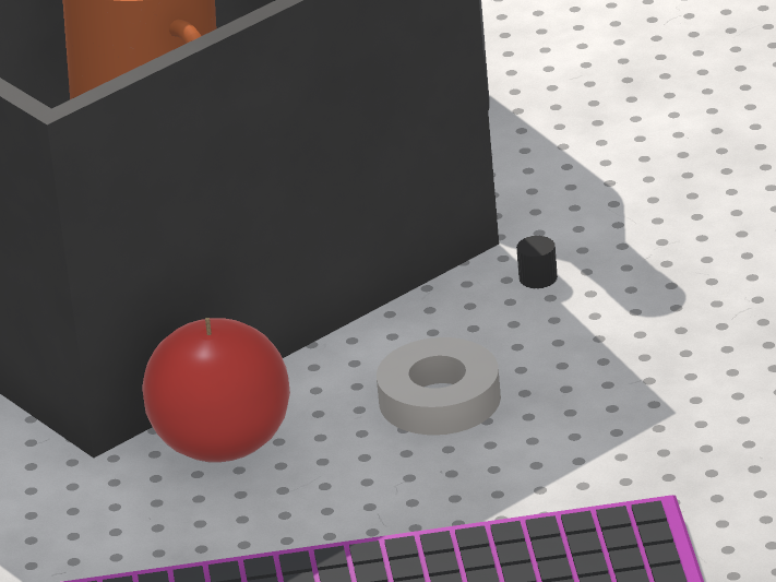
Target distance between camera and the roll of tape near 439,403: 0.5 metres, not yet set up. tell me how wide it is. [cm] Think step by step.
Distance ≈ 262.3 cm
Edge pixels: (378, 385), (499, 385)
Size in pixels = 499 - 378 = 121 px
Focal length ≈ 4710 px
Physical size = distance * size in pixels / focal length = 262.3 * 121 / 4710 = 6.7 cm
